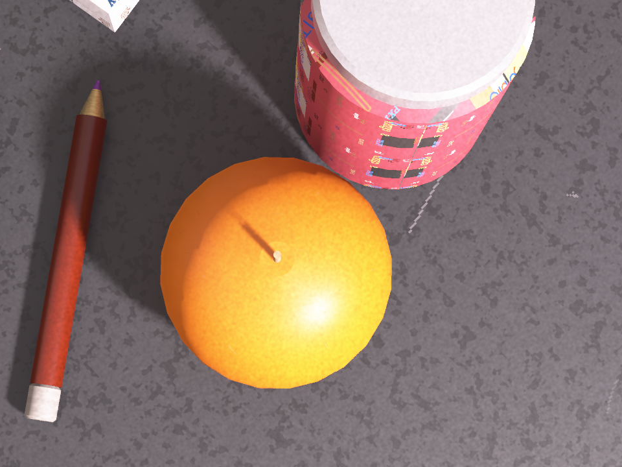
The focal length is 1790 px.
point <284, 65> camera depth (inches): 26.5
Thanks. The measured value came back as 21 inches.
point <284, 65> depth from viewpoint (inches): 21
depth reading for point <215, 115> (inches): 20.9
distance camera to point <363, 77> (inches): 16.4
